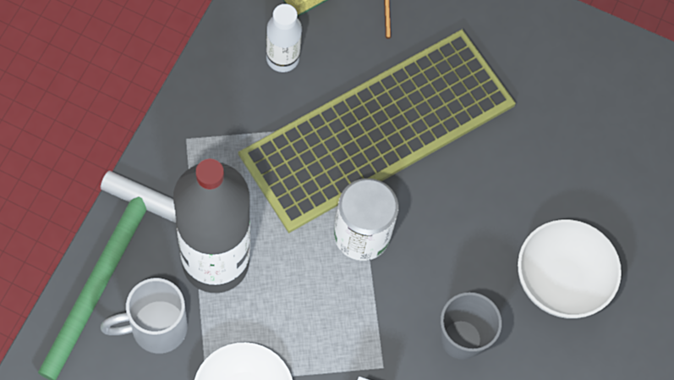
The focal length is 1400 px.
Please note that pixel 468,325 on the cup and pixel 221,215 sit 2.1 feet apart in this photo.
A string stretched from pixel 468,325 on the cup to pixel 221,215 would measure 2.1 feet.
